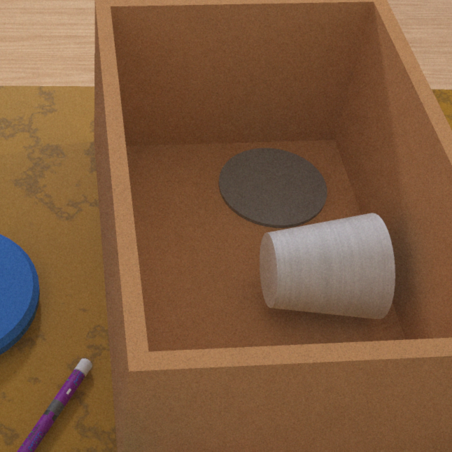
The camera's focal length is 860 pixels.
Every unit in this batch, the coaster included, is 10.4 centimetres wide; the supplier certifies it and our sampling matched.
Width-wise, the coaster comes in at 10.4 centimetres.
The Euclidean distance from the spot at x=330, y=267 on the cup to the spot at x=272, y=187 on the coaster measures 16.9 centimetres.
